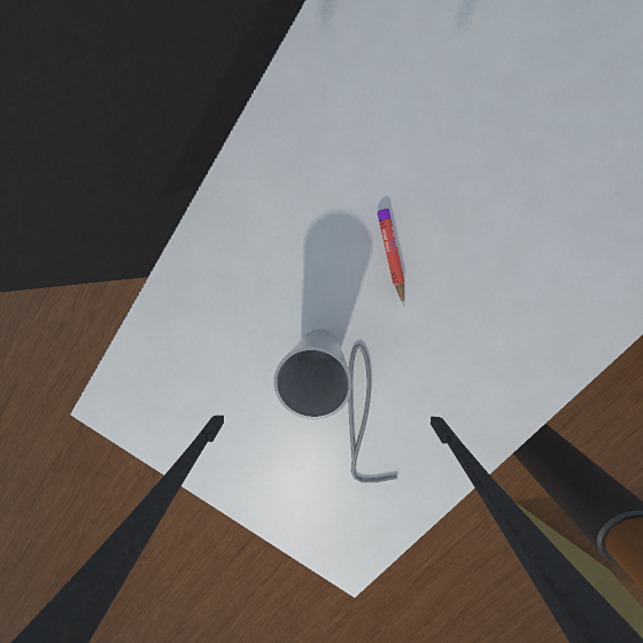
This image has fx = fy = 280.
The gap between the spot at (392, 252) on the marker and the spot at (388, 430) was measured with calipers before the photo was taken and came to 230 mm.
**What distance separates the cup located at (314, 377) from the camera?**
328 mm

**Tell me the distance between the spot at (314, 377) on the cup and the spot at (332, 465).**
152 mm

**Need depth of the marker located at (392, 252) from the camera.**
311 mm

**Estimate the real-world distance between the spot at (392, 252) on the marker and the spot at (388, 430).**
230 mm

